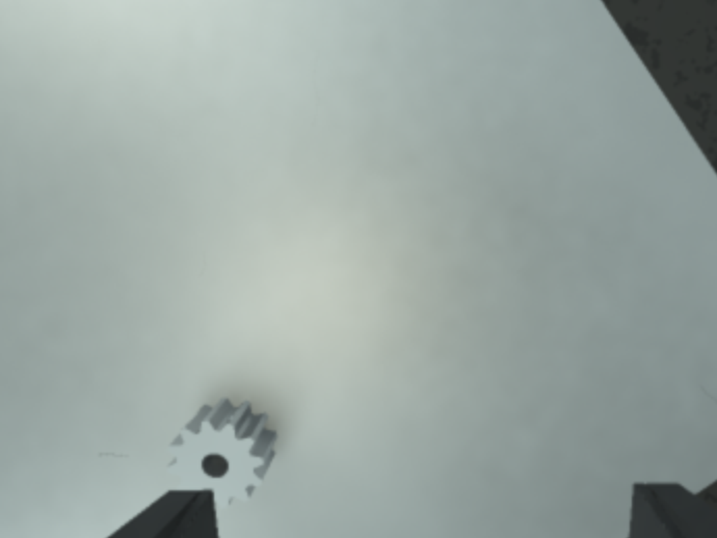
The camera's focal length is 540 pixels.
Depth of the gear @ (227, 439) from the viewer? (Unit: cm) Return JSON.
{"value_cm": 19}
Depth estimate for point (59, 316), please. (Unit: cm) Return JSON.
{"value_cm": 20.8}
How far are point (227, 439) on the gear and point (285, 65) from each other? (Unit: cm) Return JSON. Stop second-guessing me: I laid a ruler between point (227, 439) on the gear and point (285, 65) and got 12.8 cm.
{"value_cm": 12.8}
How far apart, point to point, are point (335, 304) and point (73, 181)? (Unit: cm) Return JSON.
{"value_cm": 9.9}
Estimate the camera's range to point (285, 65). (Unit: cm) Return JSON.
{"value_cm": 18.3}
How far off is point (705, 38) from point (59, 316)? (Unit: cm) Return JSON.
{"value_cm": 24.3}
